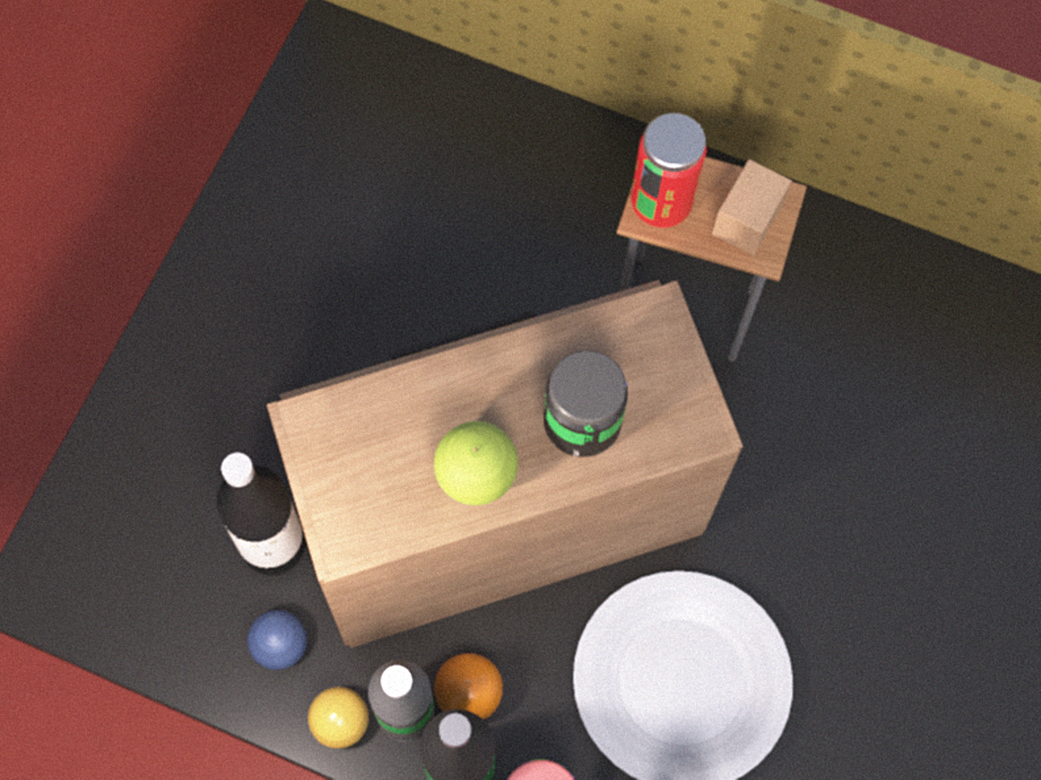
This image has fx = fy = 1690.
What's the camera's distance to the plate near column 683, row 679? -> 1.92 m
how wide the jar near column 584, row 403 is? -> 0.07 m
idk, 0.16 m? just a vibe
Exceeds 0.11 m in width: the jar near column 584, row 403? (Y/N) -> N
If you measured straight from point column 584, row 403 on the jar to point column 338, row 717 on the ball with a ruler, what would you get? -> 0.5 m
